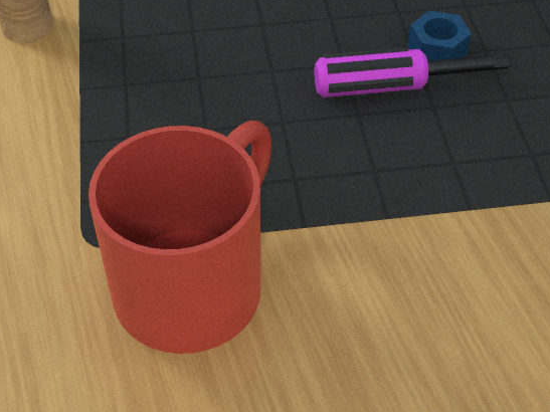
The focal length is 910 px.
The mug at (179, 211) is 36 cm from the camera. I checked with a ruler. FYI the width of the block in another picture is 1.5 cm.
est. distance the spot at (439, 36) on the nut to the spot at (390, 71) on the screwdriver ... 5.2 cm
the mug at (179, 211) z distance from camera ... 36 cm
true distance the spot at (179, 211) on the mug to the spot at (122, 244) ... 6.9 cm
